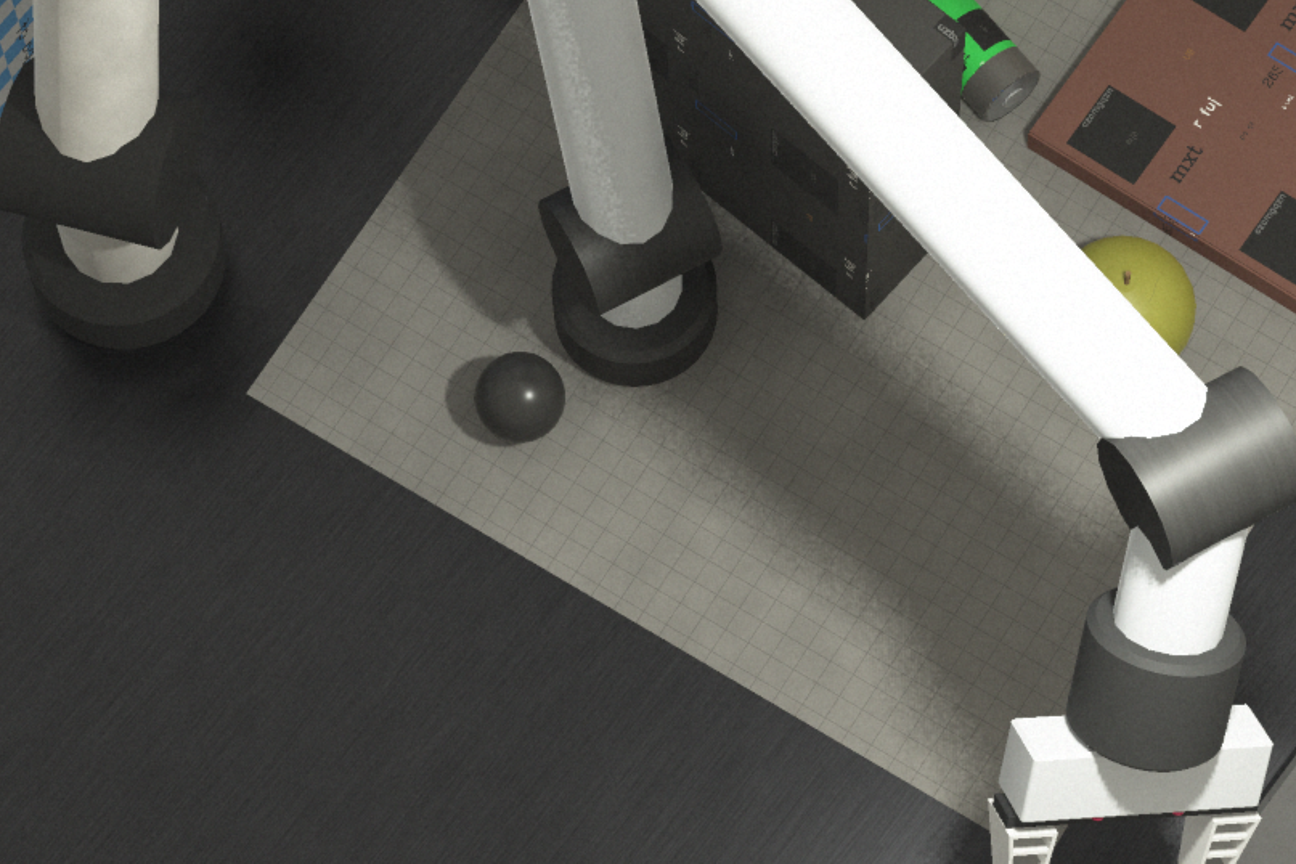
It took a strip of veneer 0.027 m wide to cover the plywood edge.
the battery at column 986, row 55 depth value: 2.3 m
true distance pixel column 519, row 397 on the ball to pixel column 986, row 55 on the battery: 0.3 m
